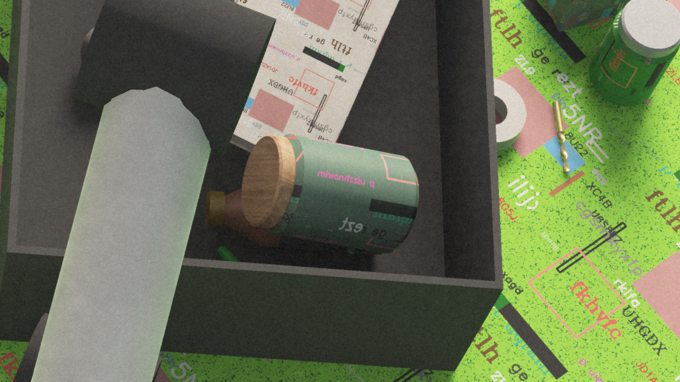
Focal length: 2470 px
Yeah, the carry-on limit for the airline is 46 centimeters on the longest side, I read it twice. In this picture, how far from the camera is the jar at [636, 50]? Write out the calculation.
Actual size ~ 6.3 cm
Edge pixels: (606, 34), (667, 68)
Size in pixels = sqrt((667 - 606)**2 + (68 - 34)**2) = 70 px
Depth = focal length * actual size / size in pixels = 2470 * 6.3 / 70 = 222.3 cm
